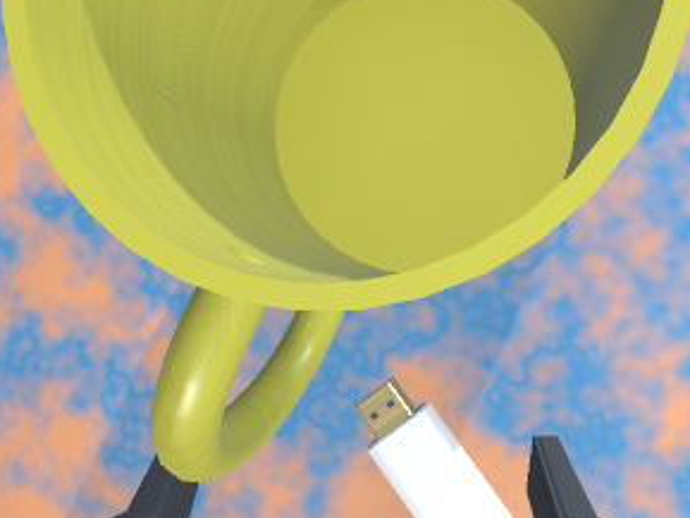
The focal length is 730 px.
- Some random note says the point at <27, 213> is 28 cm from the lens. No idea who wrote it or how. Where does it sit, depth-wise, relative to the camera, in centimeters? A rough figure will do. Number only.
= 20
